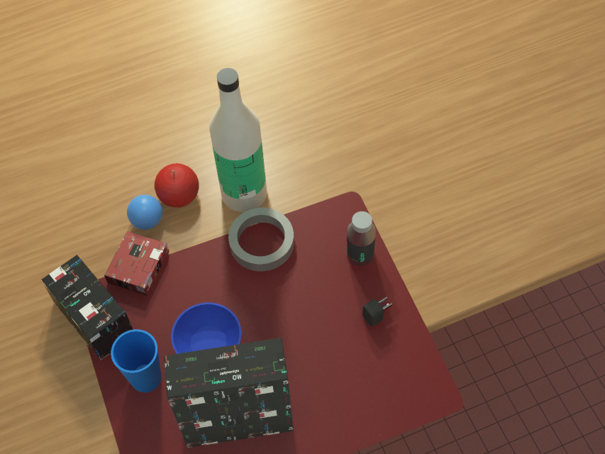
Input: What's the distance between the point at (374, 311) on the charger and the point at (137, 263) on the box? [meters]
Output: 0.38 m
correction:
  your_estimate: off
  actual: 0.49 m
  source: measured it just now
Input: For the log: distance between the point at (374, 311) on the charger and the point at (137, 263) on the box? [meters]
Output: 0.49 m
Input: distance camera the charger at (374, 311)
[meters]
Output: 1.89 m
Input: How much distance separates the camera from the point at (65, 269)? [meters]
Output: 1.89 m
